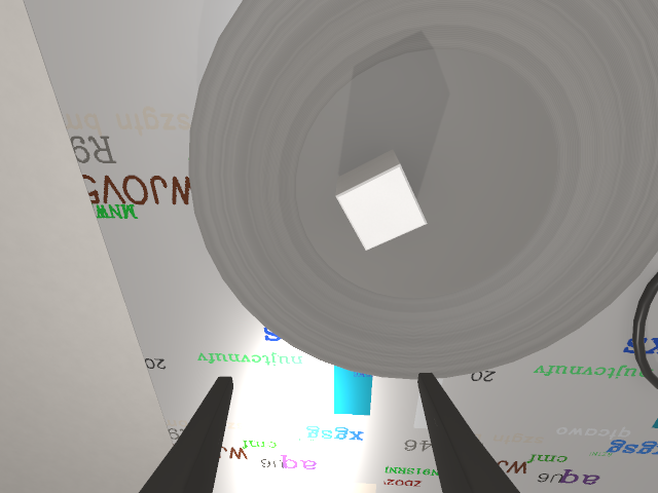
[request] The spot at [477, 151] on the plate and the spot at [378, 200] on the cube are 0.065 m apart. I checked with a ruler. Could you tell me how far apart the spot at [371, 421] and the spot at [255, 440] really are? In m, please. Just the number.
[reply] 0.108
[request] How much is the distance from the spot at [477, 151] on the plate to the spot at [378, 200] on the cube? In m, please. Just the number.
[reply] 0.065
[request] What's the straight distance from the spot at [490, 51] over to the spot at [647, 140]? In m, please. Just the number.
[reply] 0.086
